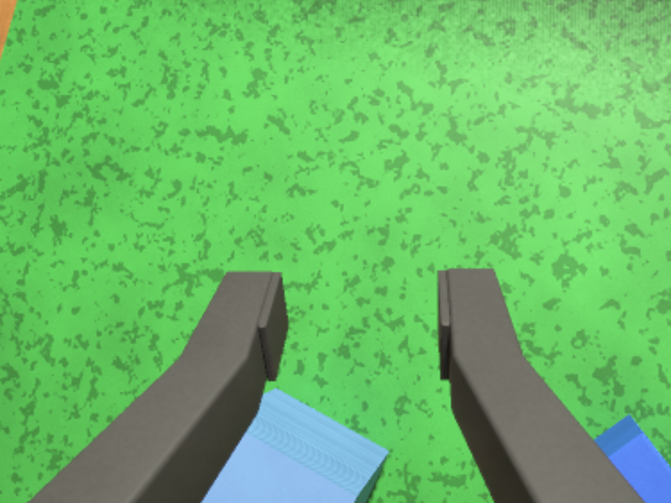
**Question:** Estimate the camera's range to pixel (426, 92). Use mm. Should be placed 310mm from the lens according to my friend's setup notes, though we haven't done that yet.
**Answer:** 308mm.

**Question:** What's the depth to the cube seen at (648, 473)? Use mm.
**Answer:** 246mm.

